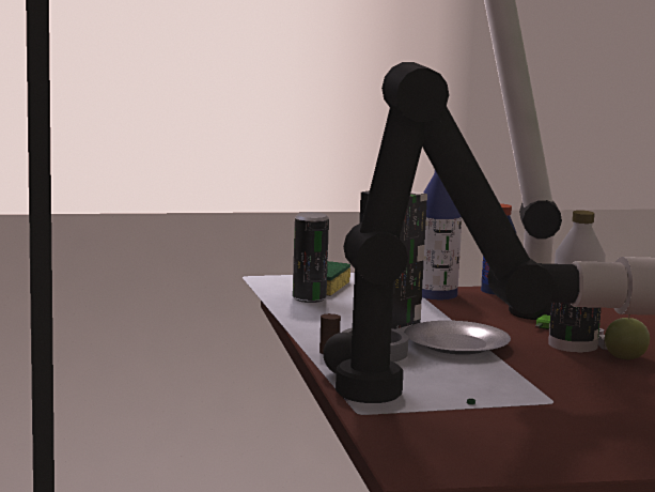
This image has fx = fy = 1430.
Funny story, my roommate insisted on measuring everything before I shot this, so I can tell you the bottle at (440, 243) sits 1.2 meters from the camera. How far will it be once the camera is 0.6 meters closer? 0.6 meters
